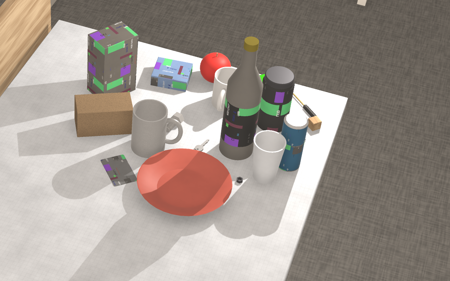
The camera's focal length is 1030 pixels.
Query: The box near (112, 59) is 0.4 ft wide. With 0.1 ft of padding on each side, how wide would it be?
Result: 0.6 ft
